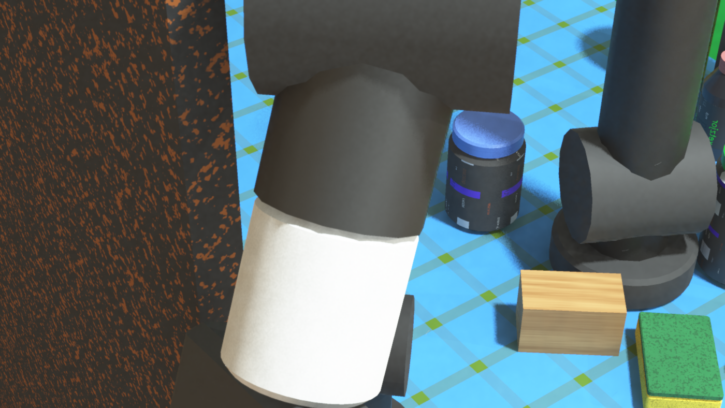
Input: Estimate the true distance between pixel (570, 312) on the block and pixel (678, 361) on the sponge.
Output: around 9.2 cm
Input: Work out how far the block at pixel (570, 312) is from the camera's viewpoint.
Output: around 100.3 cm
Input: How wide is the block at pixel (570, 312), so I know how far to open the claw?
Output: around 8.8 cm
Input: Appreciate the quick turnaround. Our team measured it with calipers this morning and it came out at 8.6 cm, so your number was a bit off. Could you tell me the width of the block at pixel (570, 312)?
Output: 8.6 cm
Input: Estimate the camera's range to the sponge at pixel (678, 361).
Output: around 96.5 cm
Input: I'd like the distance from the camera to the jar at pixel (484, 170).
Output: around 106.9 cm
